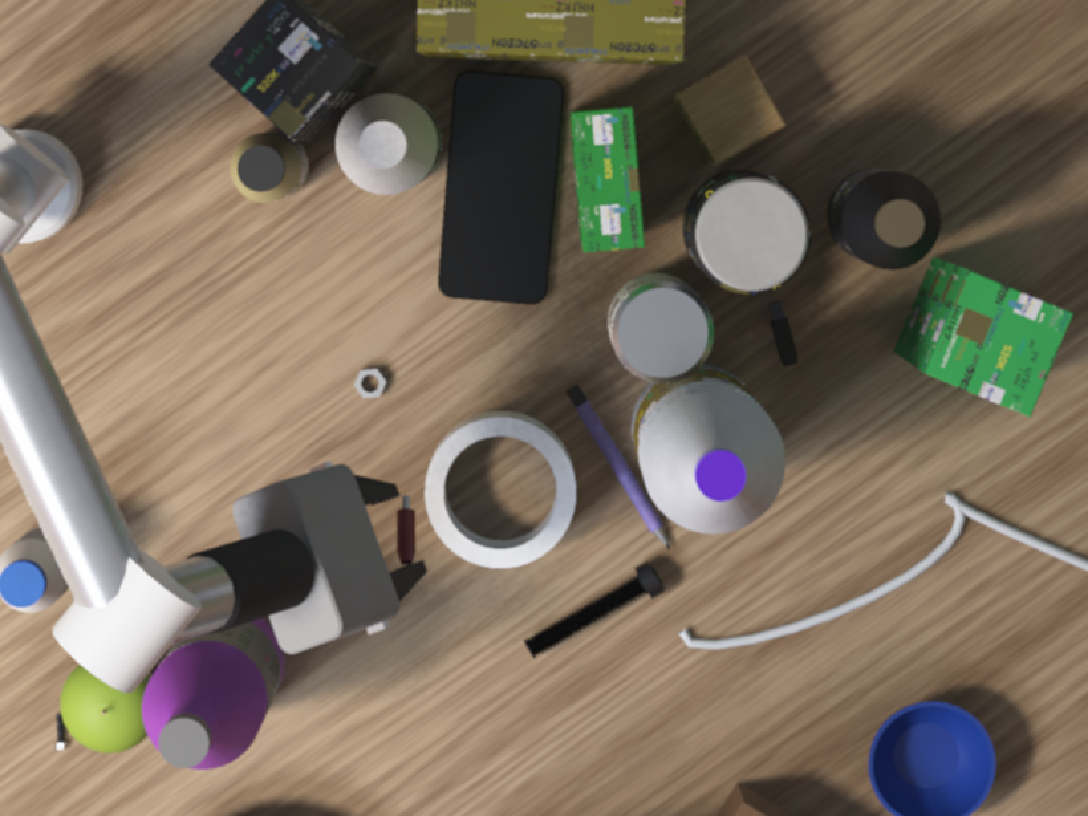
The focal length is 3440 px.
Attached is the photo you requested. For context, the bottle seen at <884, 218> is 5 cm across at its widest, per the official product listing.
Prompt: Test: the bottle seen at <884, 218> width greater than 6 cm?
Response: No

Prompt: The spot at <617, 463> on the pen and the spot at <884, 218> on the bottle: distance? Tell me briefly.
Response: Straight line: 24 cm.

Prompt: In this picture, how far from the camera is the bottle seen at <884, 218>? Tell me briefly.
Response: 176 cm from the camera.

